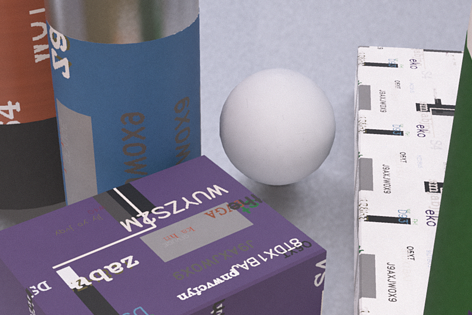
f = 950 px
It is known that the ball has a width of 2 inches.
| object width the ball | 2 inches. |
